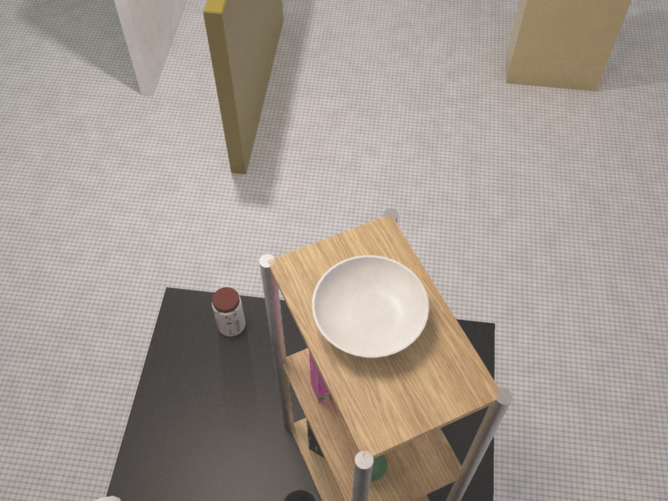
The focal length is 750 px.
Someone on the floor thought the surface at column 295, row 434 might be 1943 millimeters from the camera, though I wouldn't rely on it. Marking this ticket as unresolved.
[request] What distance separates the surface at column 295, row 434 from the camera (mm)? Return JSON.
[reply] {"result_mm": 1552}
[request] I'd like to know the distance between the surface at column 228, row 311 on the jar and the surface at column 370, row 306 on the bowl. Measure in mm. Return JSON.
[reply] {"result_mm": 661}
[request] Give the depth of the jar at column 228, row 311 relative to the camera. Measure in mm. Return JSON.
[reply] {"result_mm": 1595}
